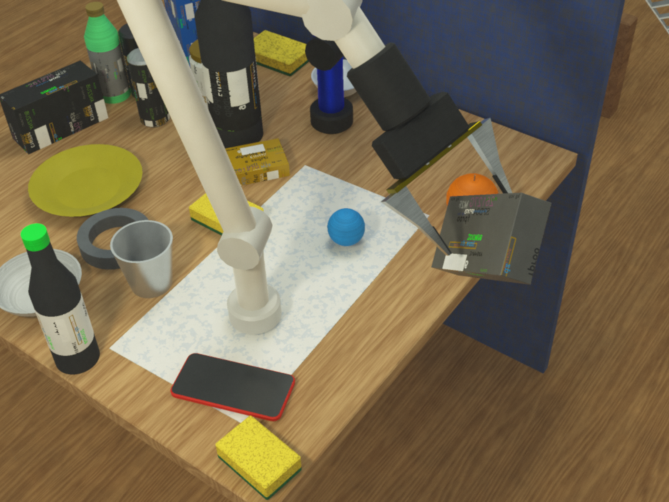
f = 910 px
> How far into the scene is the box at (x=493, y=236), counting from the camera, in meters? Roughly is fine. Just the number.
1.02
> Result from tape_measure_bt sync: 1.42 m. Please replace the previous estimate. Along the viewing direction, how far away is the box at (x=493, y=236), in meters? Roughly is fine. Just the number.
1.42
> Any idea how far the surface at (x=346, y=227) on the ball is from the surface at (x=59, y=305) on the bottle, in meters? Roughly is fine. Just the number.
0.59
